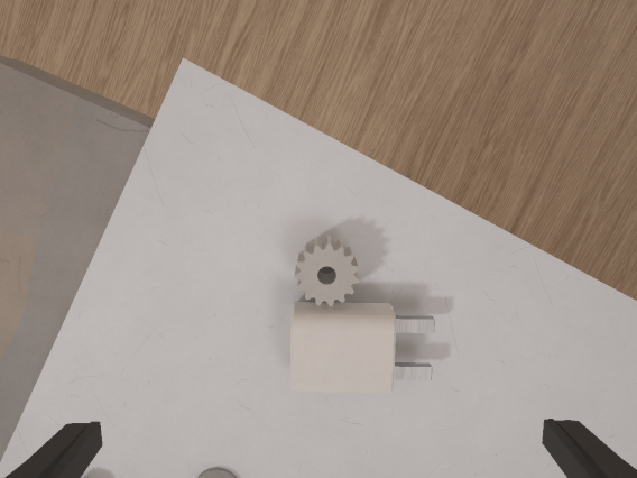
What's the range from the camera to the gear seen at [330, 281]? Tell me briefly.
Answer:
It's 20.3 cm away.
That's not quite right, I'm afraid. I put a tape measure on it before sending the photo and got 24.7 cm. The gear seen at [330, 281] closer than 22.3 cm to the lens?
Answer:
No
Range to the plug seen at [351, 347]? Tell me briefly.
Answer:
24.4 cm from the camera.
